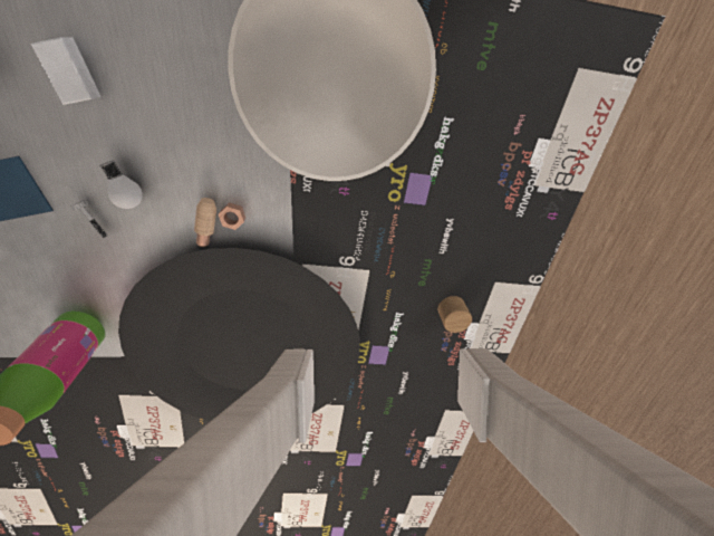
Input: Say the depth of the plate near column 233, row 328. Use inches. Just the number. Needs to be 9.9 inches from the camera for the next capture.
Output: 15.8
